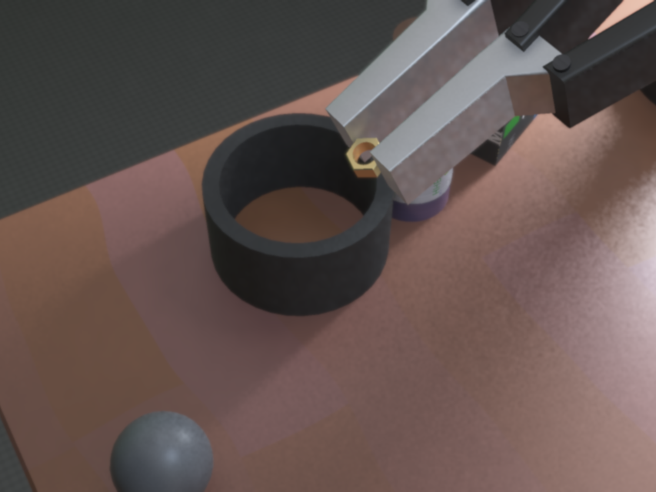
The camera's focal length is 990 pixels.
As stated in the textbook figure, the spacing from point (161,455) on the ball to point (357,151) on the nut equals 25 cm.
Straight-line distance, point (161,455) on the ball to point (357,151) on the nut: 25 cm.
